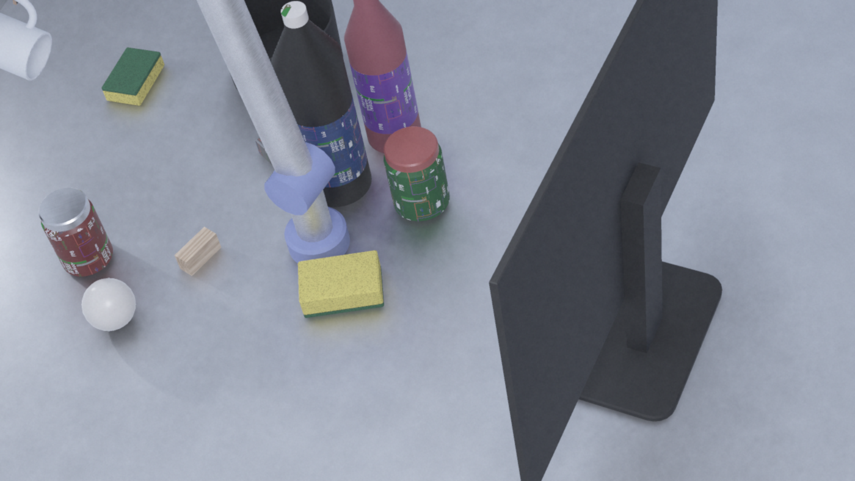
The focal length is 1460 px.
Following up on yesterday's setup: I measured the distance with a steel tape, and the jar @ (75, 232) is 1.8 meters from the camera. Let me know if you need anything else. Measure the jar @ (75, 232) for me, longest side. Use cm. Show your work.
Distance ≈ 180.0 cm (as stated)
Edge pixels: (55, 191), (95, 272)
Apparent size = √((95 − 55)² + (272 − 191)²) = 90 px
Physical size = distance × apparent size / focal length = 180.0 × 90 / 1460 = 11.1 cm
